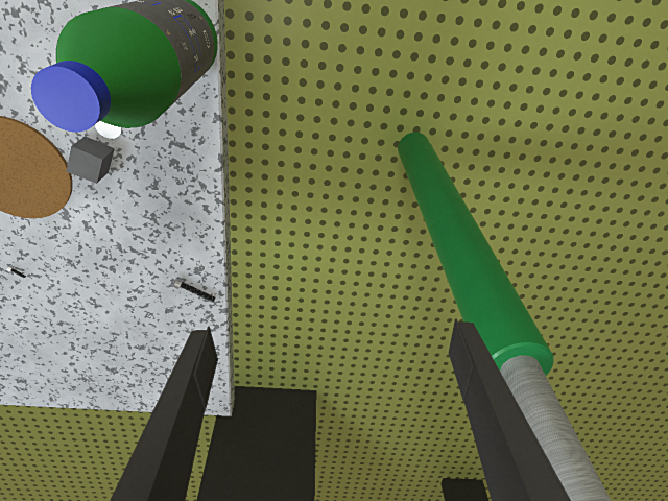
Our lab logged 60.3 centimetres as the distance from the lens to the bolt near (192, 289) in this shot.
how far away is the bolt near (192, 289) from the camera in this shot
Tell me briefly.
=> It's 60.3 centimetres.
